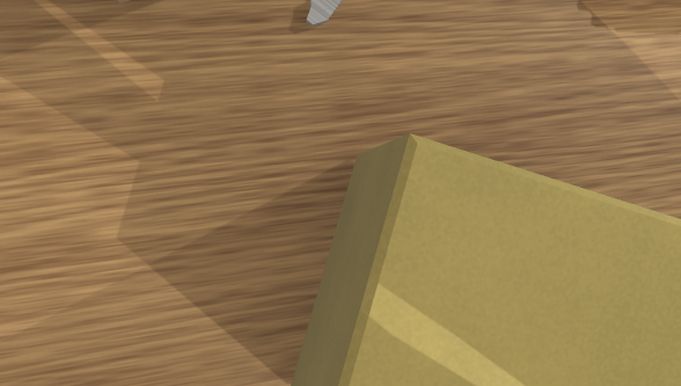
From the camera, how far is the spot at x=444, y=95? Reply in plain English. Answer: Looks like 0.15 meters.
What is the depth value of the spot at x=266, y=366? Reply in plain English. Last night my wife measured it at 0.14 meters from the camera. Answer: The stated value is 0.14 meters.
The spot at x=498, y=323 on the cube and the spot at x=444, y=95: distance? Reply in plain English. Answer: Straight line: 0.072 meters.
